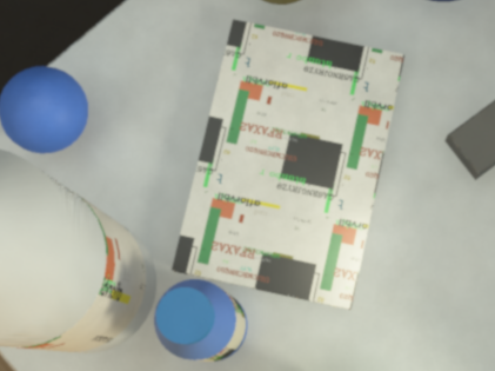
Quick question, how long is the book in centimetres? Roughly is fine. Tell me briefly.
Roughly 17 centimetres at its longest.
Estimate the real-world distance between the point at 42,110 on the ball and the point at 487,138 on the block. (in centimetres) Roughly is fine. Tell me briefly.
approx 28 centimetres
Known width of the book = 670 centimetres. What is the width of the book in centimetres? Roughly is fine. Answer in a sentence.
That 670 centimetres doesn't fit this picture. I'd estimate 12 centimetres.
